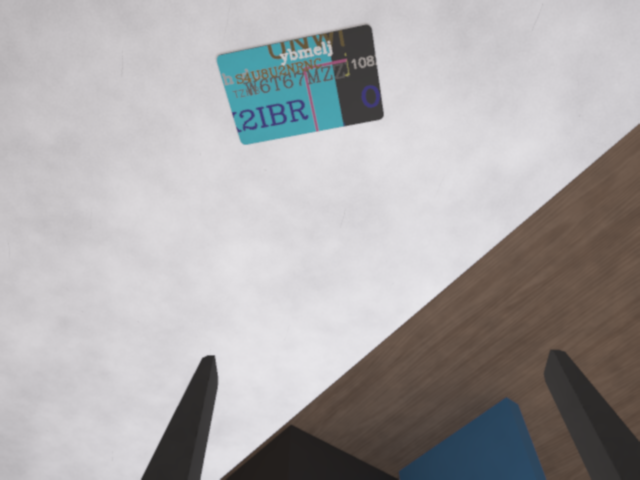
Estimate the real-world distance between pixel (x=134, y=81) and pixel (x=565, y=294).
It's about 138 cm.
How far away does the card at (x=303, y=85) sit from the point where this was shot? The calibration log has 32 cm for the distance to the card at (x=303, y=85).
That's given as 32 cm.
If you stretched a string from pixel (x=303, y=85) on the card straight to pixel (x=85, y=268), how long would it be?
Straight line: 20.1 cm.
